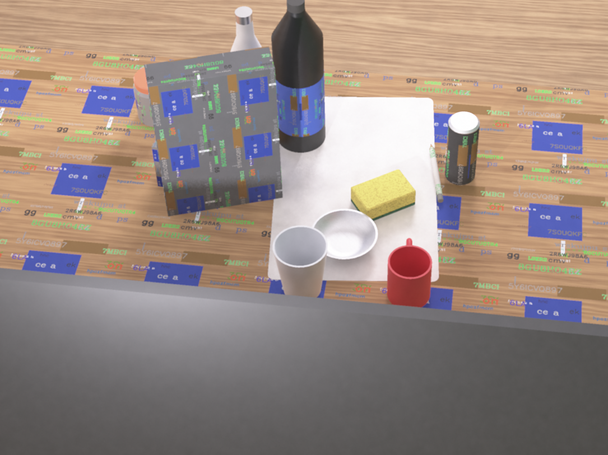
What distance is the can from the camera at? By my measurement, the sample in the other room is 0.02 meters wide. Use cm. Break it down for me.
Physical span ≈ 5.1 cm
Edge pixels: (447, 147), (477, 149)
Apparent span = √((477 - 447)² + (149 - 147)²) = 30 px
Focal length ≈ 1320 px
Distance = focal length · physical span / apparent span = 1320 · 5.1 / 30 = 224.4 cm
